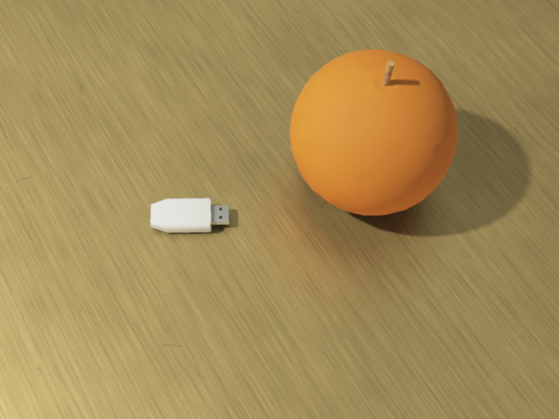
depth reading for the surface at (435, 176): 303 millimeters.
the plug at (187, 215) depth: 322 millimeters.
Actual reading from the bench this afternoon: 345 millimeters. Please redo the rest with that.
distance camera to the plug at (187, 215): 345 millimeters.
